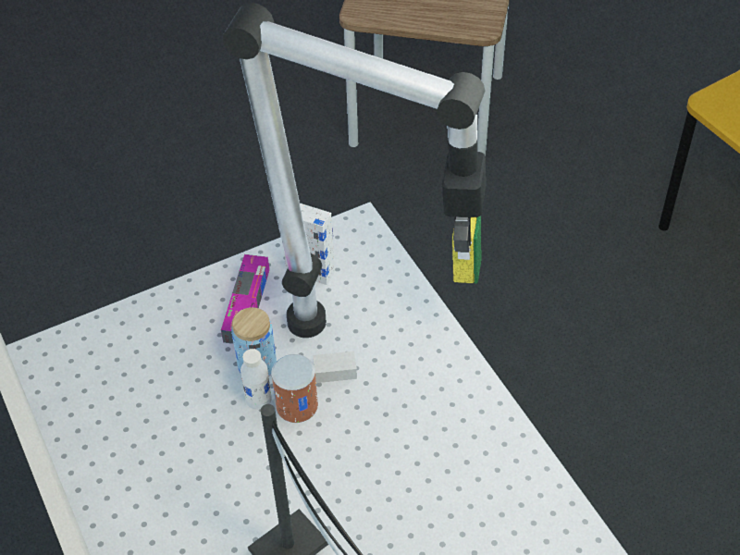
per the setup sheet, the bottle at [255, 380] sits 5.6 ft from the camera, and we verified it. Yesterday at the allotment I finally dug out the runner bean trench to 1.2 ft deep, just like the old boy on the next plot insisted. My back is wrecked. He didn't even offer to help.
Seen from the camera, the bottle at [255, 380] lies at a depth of 5.6 ft.
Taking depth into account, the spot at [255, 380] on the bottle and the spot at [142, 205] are 4.1 ft apart.
